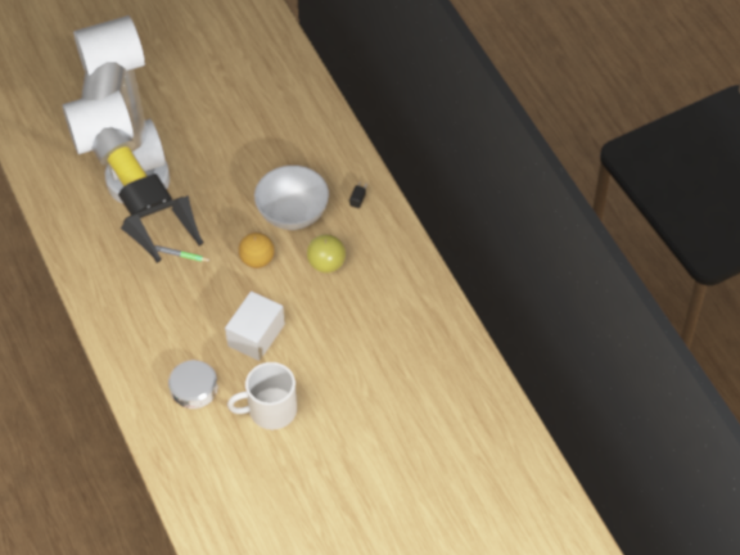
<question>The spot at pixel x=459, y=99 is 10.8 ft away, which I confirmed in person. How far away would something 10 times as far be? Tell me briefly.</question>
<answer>It works out to 108 ft.</answer>
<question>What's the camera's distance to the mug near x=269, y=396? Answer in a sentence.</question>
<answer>The distance from the camera to the mug near x=269, y=396 is 10 ft.</answer>
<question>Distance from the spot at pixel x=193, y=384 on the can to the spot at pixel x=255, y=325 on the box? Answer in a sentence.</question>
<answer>The direct distance between the spot at pixel x=255, y=325 on the box and the spot at pixel x=193, y=384 on the can works out to 0.5 ft.</answer>
